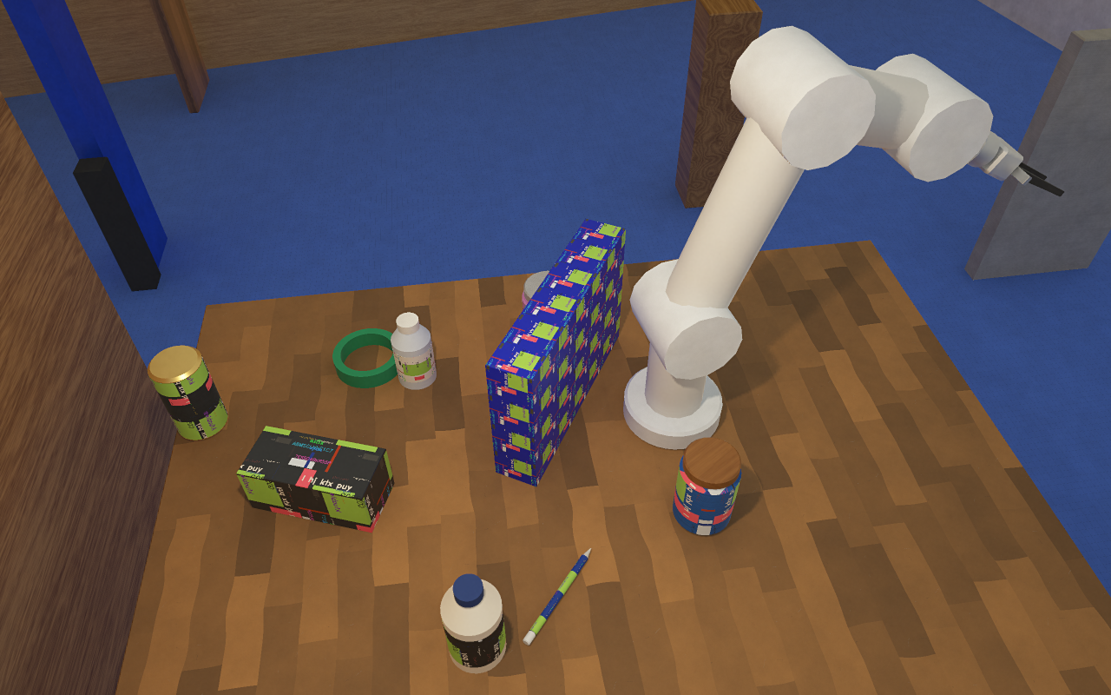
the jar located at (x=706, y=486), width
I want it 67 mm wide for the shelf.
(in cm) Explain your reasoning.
Distance from the camera ≈ 93.3 cm
Edges: (677, 481), (737, 491)
Size in pixels = √((737 - 677)² + (491 - 481)²) = 61 px
Focal length ≈ 820 px
True size = distance from the camera · size in pixels / focal length = 93.3 · 61 / 820 = 6.9 cm
